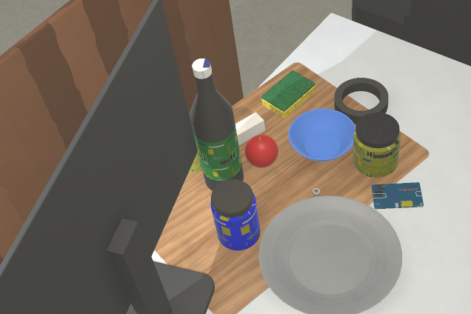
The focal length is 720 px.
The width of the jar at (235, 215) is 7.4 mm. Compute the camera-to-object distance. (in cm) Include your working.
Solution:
7.4 mm can't be right, so I'll go by the picture.
True size ≈ 7.4 cm
Edge pixels: (214, 219), (257, 209)
Size in the image = √((257 − 214)² + (219 − 209)²) = 44 px
Depth = focal length × true size / size in the image = 720 × 7.4 / 44 = 121.1 cm
